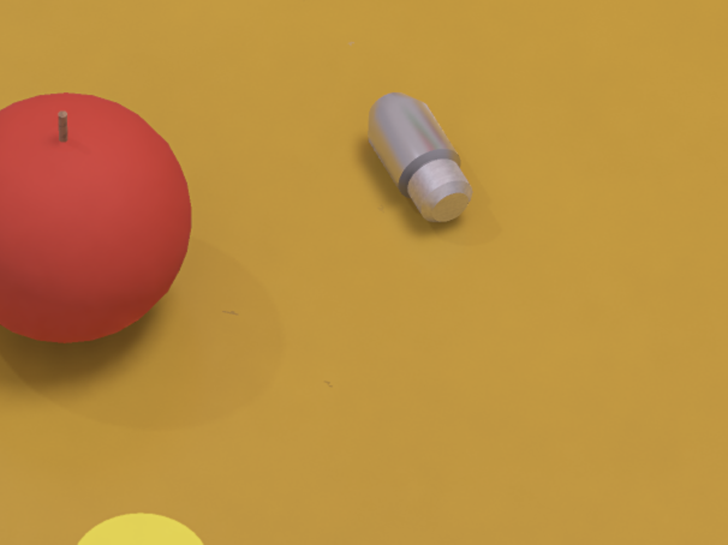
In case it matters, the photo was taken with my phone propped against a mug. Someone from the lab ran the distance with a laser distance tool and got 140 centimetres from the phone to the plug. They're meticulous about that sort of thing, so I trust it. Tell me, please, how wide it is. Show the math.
Depth = 140.0 cm (your figure)
Edges: (390, 174), (448, 139)
Size in pixels = √((448 - 390)² + (174 - 139)²) = 68 px
Focal length ≈ 4980 px
Real size = depth · size in pixels / focal length = 140.0 · 68 / 4980 = 1.9 cm
